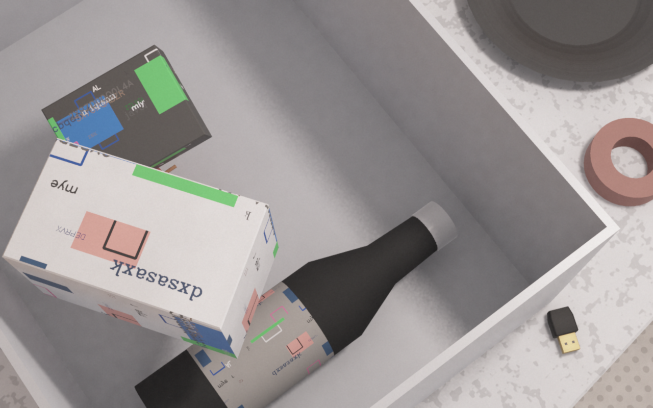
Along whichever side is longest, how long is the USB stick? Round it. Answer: I'd put the USB stick at 3 centimetres.
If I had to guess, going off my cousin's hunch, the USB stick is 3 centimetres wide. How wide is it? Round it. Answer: Around 2 centimetres, I'd say.
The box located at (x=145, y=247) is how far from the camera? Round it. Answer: Somewhere near 51 centimetres.
